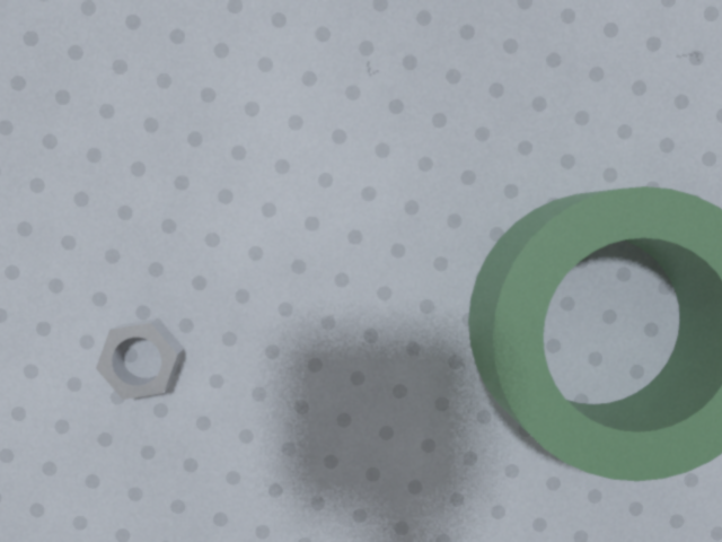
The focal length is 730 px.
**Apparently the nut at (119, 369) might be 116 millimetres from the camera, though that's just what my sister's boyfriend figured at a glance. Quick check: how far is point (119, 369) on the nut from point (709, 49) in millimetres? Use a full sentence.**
Going straight from point (119, 369) on the nut to point (709, 49) covers 124 millimetres.

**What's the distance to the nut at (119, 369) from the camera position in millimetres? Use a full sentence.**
Seen from the camera, the nut at (119, 369) lies at a depth of 131 millimetres.

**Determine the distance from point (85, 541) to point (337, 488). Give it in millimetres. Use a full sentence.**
Point (85, 541) and point (337, 488) are 49 millimetres apart.

